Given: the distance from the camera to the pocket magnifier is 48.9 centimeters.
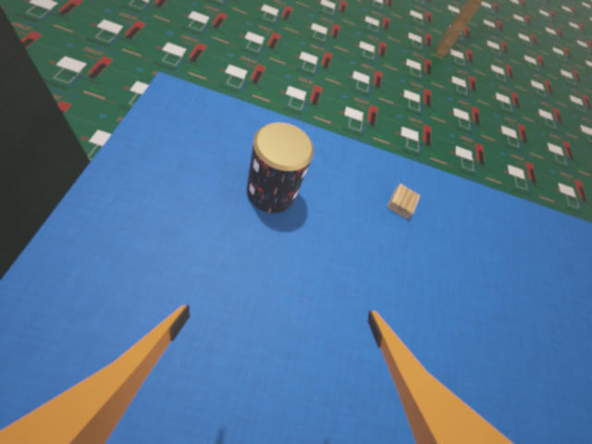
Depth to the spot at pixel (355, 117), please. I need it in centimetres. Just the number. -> 171.1
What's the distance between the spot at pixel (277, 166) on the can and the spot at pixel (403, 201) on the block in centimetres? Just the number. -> 23.7
